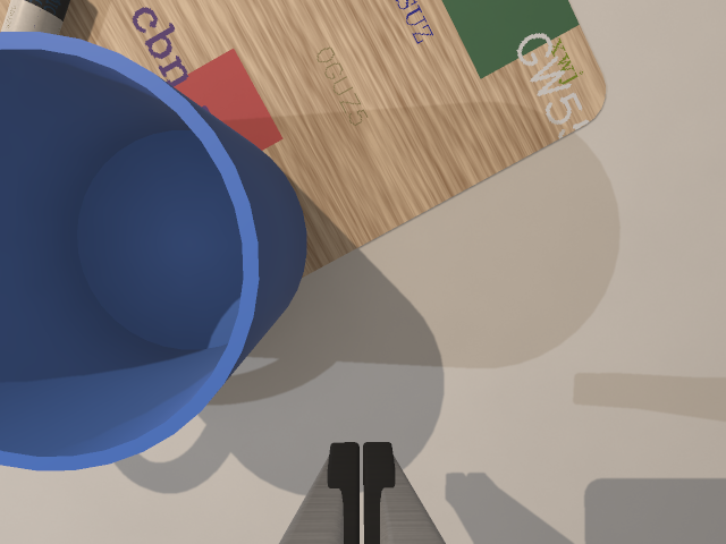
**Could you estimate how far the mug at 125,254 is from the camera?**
The mug at 125,254 sits about 16.7cm away.

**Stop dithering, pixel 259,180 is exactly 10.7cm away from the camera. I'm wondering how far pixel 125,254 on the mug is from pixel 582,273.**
Straight line: 16.6cm.

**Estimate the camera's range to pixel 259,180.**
Using the given value, 10.7cm.

